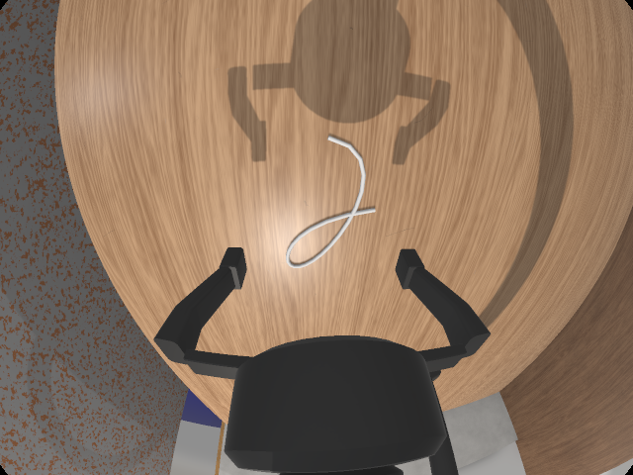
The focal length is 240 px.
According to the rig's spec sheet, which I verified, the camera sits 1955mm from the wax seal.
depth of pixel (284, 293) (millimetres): 276
